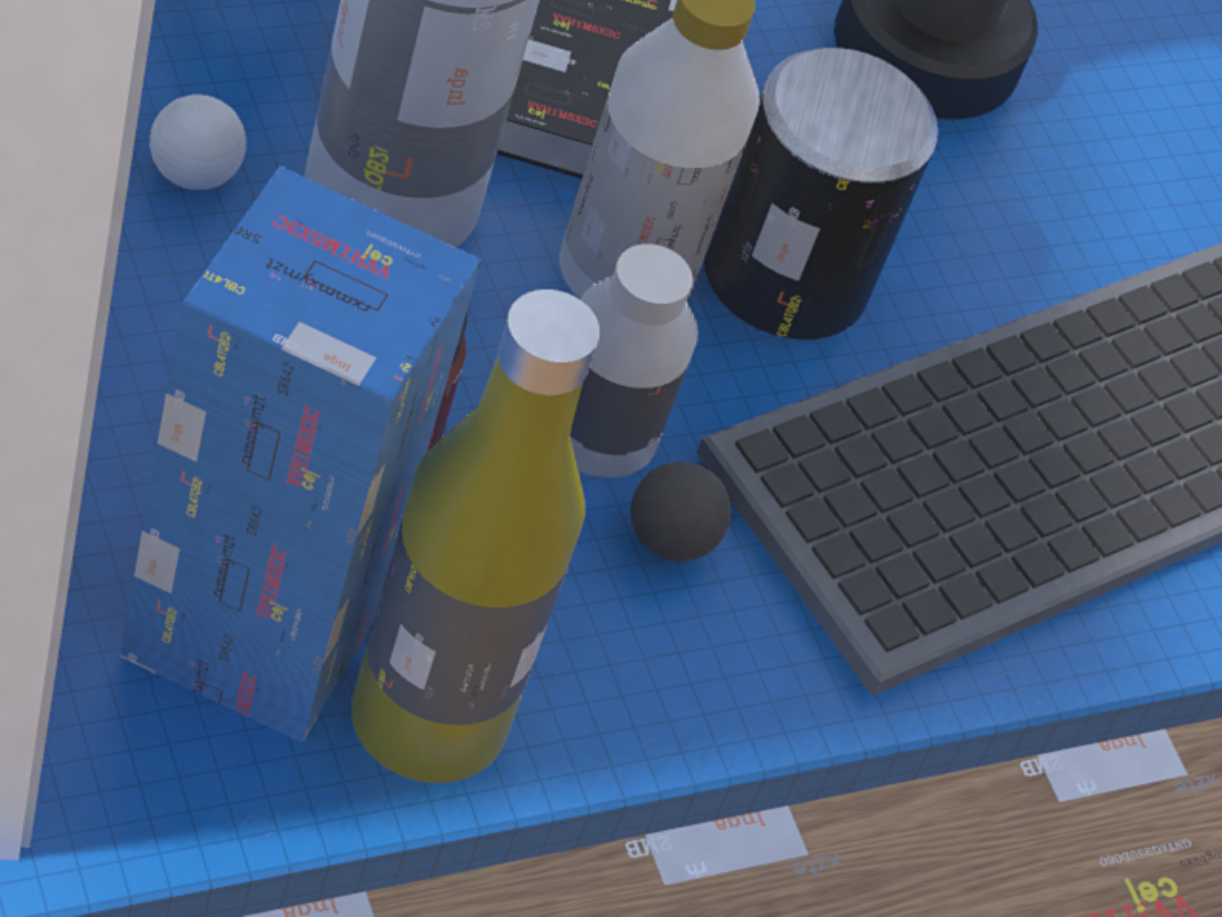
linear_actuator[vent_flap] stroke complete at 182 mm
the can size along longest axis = 126 mm.
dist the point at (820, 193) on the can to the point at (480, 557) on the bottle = 280 mm.
